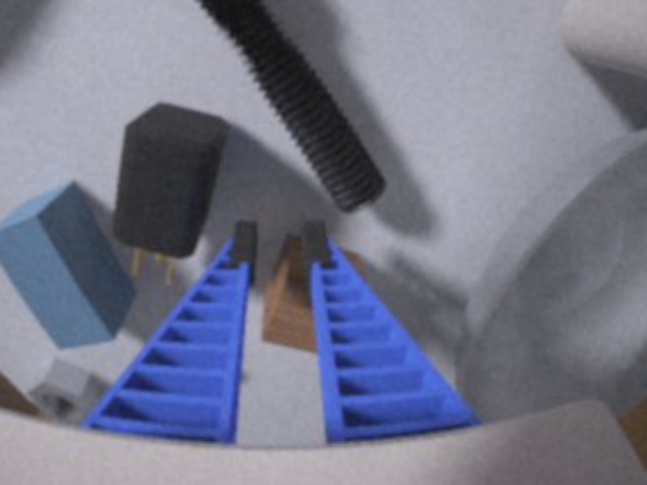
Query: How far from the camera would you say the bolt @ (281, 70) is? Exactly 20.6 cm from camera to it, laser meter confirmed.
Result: 20.6 cm
